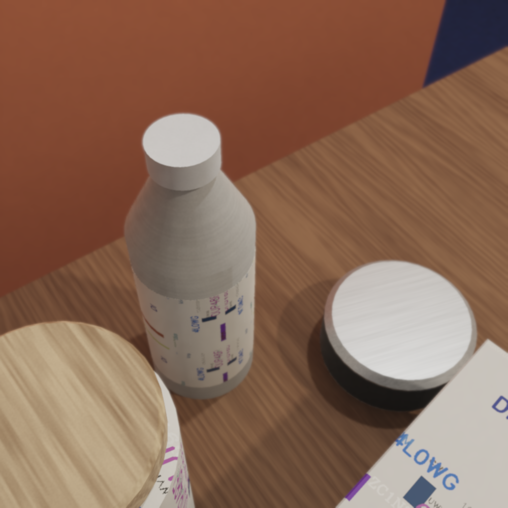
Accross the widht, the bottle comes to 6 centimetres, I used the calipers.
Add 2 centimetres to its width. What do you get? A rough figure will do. 8 centimetres
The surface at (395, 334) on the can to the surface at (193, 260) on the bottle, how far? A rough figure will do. about 15 centimetres
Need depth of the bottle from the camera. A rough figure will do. about 30 centimetres
